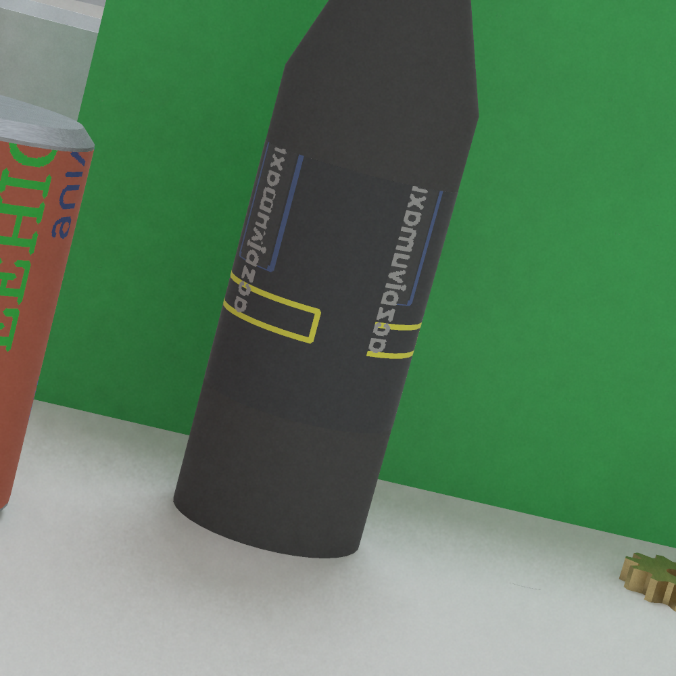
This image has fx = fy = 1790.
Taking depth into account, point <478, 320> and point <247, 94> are 11cm apart.
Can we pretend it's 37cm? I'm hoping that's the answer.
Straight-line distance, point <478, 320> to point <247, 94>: 11cm.
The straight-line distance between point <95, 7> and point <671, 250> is 428cm.
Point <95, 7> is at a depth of 476cm.
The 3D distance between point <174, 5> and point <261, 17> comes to 3cm.
